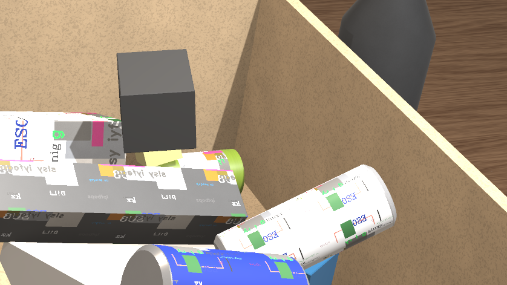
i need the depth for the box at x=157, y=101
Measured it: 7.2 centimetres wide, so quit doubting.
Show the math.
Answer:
Physical size ≈ 7.2 cm (your figure)
Edges: (120, 103), (194, 98)
Size in the image = √((194 − 120)² + (103 − 98)²) = 74 px
Focal length ≈ 1220 px
Distance from the camera = focal length × physical size / size in the image = 1220 × 7.2 / 74 = 118.7 cm
